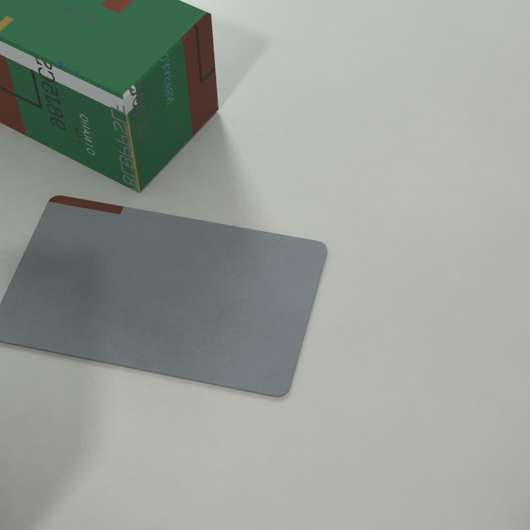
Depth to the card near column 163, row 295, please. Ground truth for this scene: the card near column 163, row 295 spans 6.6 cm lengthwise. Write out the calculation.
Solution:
Actual size = 6.6 cm (your figure)
Opposite edges: (18, 263), (307, 321)
Size in the image = sqrt((307 - 18)**2 + (321 - 263)**2) = 295 px
Focal length ~ 1190 px
Distance = focal length * actual size / size in the image = 1190 * 6.6 / 295 = 26.6 cm
